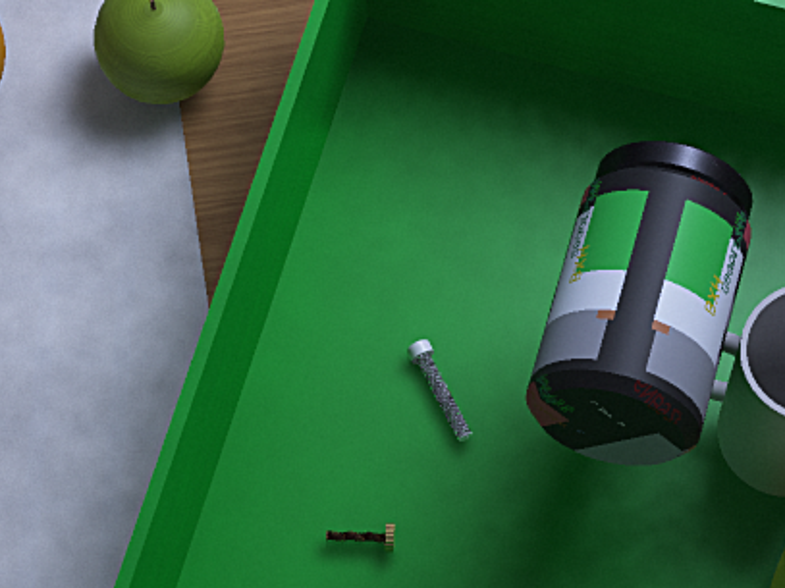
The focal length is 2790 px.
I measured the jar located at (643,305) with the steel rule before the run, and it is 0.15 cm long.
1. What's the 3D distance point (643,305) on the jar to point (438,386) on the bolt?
around 0.18 m
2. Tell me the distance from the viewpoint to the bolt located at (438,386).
around 1.4 m
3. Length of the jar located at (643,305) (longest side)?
0.15 cm can't be right. It looks like about 0.15 m.
